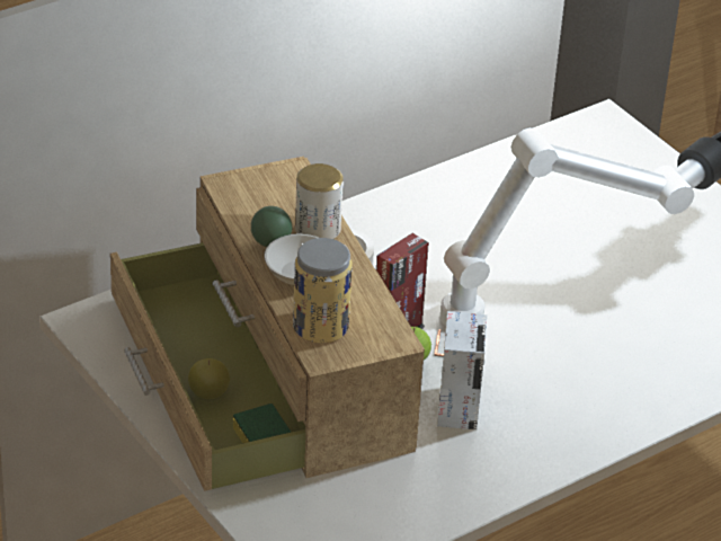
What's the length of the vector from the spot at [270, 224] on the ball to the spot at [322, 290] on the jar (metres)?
roughly 0.24 meters
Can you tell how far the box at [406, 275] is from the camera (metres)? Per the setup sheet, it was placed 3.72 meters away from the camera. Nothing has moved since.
3.72 meters
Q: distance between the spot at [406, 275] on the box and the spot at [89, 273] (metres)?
roughly 0.66 meters
